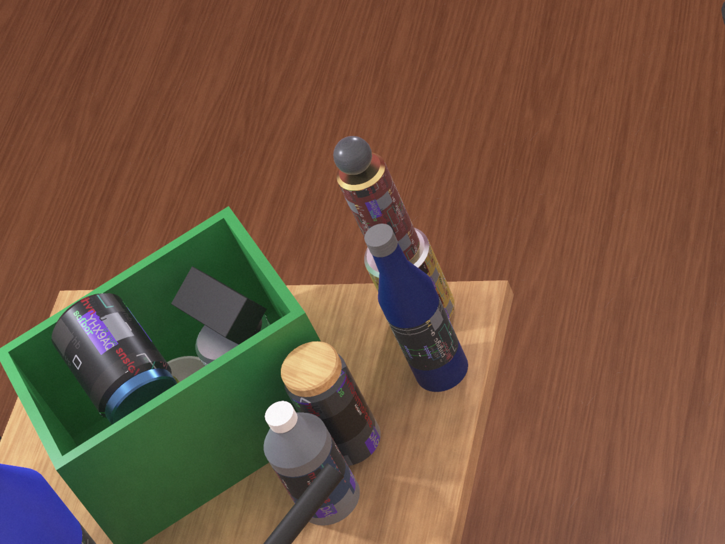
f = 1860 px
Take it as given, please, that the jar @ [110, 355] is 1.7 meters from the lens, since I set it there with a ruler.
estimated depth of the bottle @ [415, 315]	1.7 meters
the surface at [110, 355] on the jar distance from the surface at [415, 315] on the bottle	0.3 meters
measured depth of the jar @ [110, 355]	1.7 meters
